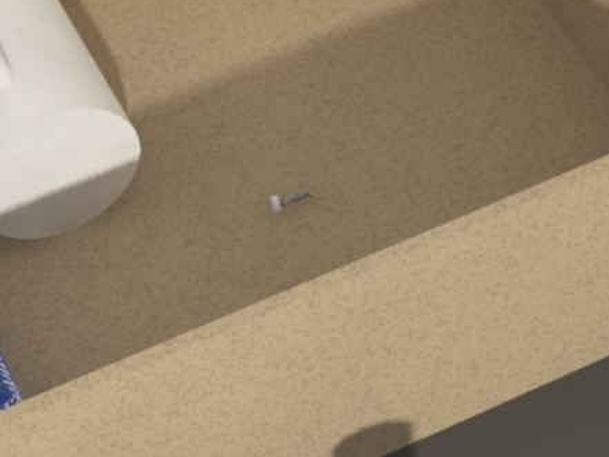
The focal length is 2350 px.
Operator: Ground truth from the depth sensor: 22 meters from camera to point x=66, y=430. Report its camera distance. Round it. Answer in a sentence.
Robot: That 22 meters doesn't fit this picture. I'd estimate 0.8 meters.
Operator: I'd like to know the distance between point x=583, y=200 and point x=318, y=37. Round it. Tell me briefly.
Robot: Around 0.23 meters, point to point.
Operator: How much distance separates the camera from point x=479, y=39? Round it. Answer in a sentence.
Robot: Point x=479, y=39 sits about 1.04 meters away.
